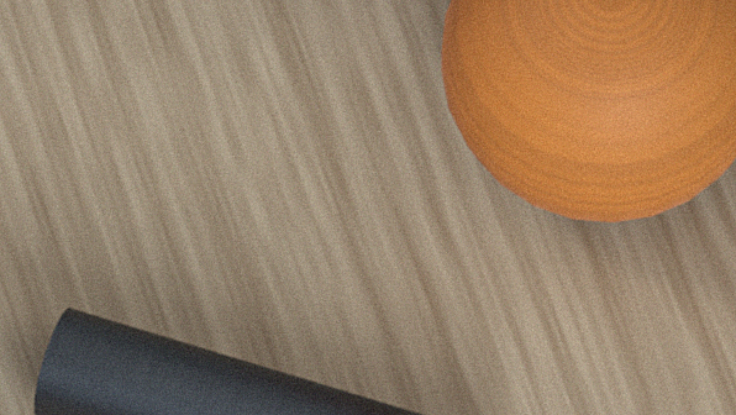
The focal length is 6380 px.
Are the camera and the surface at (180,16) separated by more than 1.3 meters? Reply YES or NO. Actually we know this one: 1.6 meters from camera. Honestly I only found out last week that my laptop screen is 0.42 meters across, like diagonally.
YES
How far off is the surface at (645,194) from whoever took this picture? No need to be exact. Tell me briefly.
The camera is 1.5 meters from the surface at (645,194).
